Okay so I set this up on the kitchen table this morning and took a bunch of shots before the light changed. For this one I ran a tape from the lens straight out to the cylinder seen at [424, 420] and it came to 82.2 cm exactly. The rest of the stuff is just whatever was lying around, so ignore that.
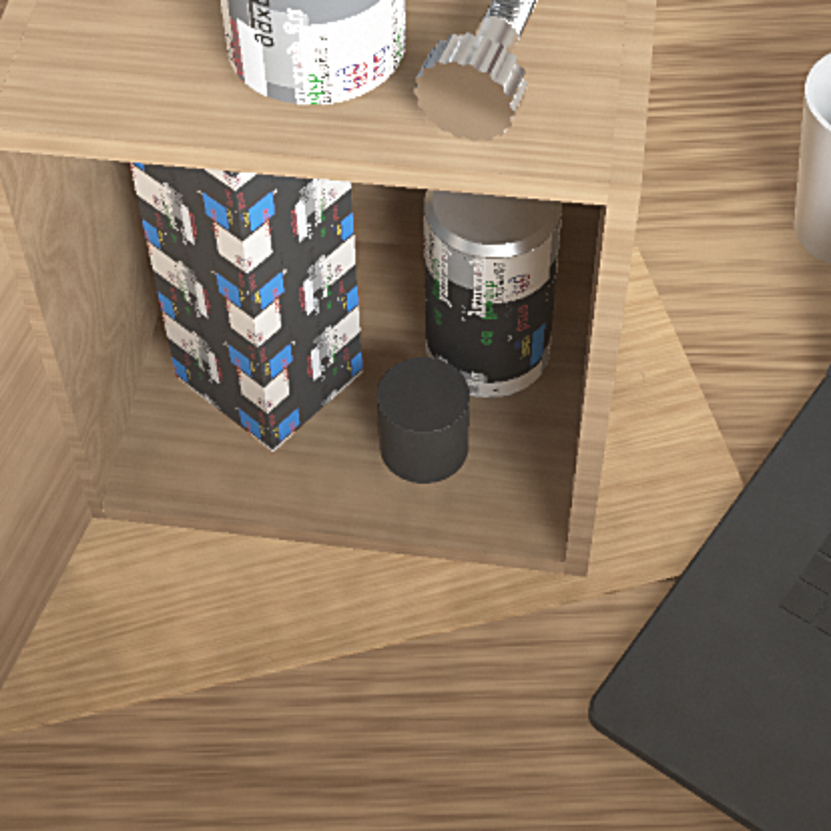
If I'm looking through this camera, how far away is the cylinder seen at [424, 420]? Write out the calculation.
Depth = 82.2 cm (as stated)
Answer: 82.2 cm
